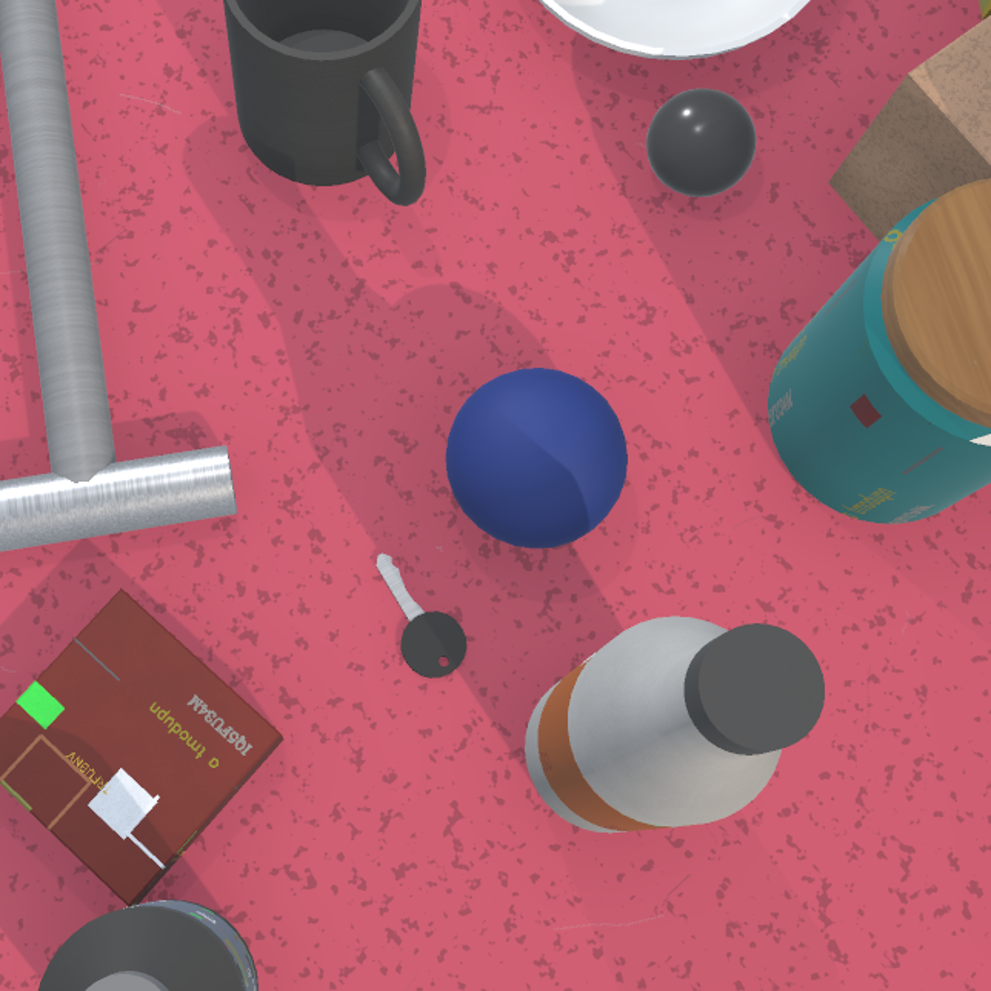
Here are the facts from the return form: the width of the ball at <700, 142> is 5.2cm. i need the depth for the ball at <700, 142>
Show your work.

Physical span = 5.2 cm, as given
Endpoints: (647, 142), (754, 142)
Apparent span = 754 - 647 = 107 px
Focal length ≈ 1650 px
Distance = focal length · physical span / apparent span = 1650 · 5.2 / 107 = 80.2 cm
